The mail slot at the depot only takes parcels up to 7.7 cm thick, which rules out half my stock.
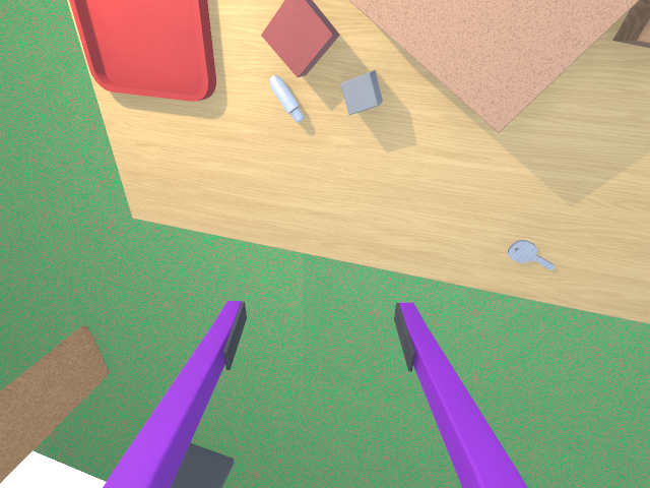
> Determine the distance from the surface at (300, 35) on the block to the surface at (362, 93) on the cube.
approximately 7.8 cm
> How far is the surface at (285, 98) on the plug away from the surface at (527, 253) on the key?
approximately 31.9 cm
